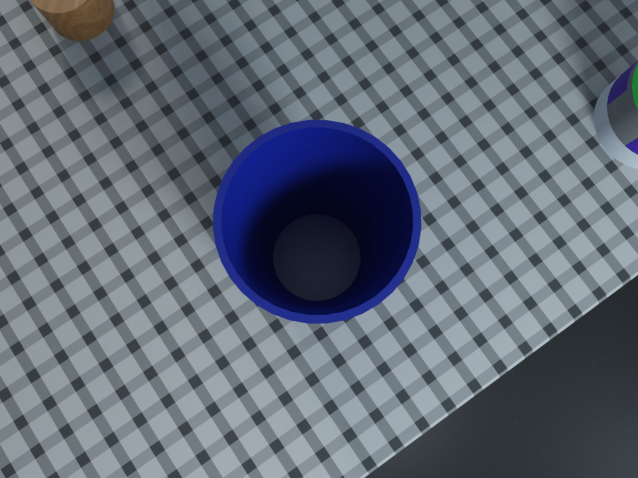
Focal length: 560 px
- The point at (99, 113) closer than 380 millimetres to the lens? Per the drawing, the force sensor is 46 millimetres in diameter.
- yes
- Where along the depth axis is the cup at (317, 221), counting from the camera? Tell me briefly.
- Roughly 304 millimetres.
